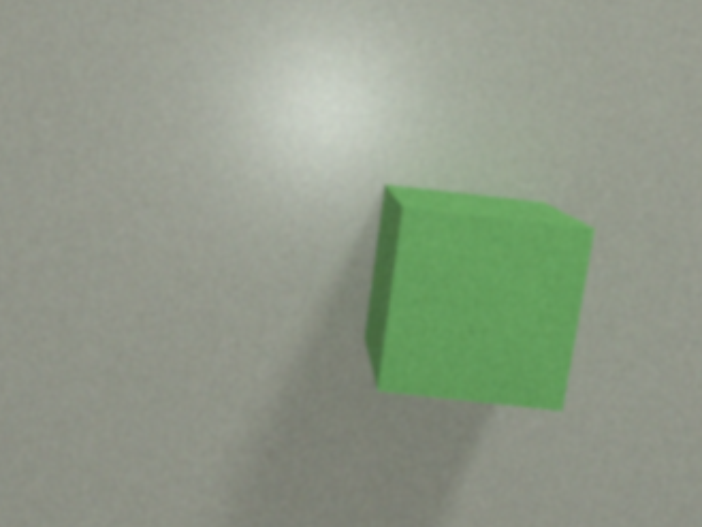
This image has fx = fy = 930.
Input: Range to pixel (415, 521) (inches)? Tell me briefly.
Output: Measured from the camera, pixel (415, 521) is 8.7 inches away.
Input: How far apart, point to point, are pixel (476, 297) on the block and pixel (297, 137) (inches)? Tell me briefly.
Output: The direct distance between pixel (476, 297) on the block and pixel (297, 137) works out to 2.2 inches.
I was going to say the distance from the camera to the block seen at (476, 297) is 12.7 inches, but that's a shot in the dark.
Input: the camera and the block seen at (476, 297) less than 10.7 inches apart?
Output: Yep.
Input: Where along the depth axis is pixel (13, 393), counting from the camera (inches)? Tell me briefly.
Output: The camera sees pixel (13, 393) at a depth of 8.2 inches.
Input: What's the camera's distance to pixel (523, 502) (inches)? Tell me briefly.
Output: Measured from the camera, pixel (523, 502) is 8.7 inches away.
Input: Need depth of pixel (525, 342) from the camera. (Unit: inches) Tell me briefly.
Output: The distance between the lens and pixel (525, 342) is 6.9 inches.
